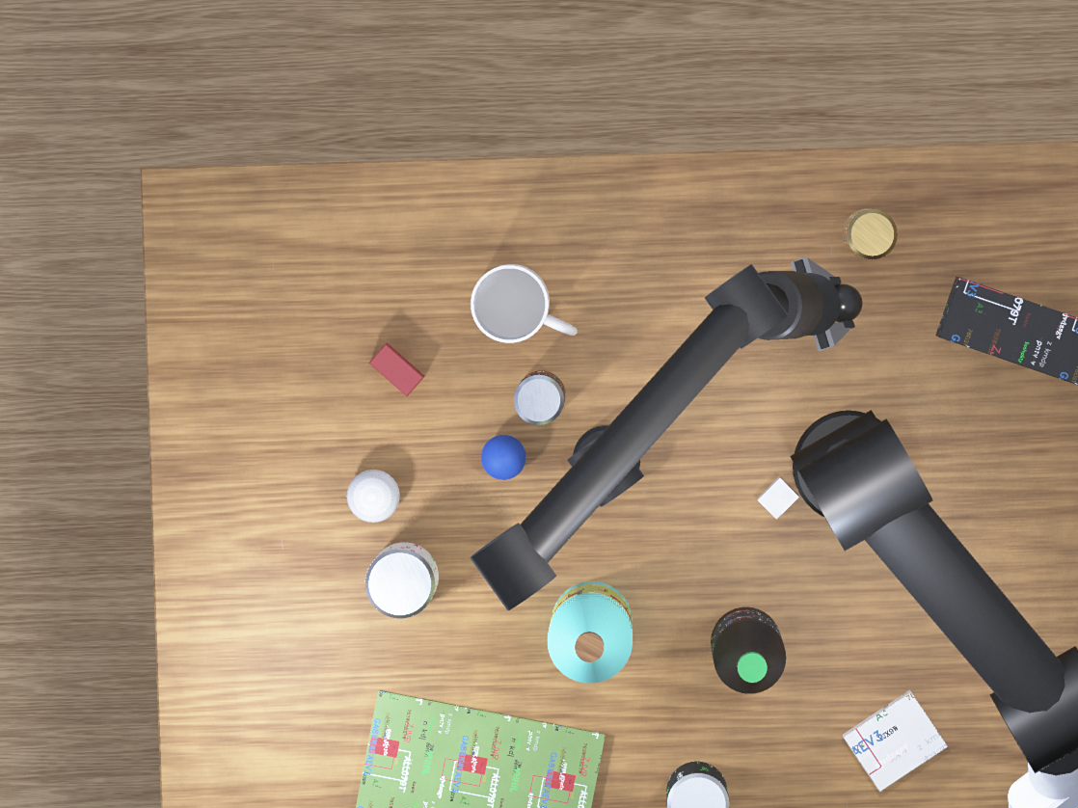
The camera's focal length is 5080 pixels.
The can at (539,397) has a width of 6 cm.
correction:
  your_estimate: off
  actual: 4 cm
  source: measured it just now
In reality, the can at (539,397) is 4 cm wide.
